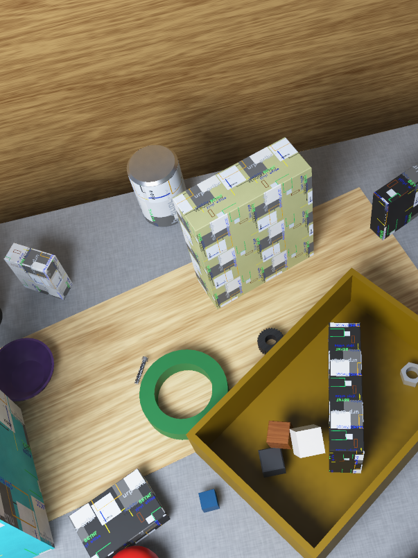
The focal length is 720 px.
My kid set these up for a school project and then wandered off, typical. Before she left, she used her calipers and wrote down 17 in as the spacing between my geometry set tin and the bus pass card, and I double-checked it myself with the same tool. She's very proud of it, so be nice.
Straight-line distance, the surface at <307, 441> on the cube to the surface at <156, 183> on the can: 16.1 in.
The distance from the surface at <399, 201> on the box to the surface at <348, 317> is 6.7 in.
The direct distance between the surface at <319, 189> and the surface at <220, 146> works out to 14.9 in.
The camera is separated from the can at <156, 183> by 39.3 in.
